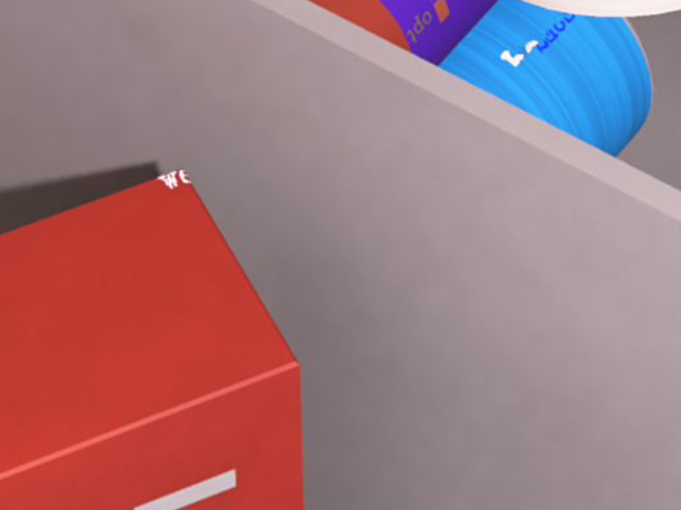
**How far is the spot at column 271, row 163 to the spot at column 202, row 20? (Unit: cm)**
It comes to 4 centimetres.

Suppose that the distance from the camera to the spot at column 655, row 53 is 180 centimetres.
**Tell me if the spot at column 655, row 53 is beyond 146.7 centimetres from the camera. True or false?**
true

